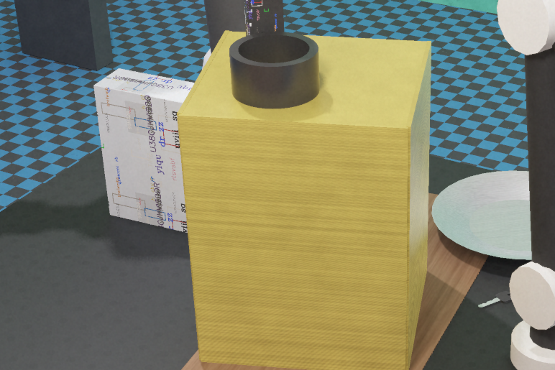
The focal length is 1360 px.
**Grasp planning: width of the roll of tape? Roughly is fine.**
9 centimeters

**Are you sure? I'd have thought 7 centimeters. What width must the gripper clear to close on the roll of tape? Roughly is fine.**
9 centimeters

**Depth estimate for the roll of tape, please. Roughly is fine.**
141 centimeters

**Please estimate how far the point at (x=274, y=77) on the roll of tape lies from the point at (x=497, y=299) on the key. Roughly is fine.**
45 centimeters

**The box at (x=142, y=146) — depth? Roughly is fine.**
179 centimeters

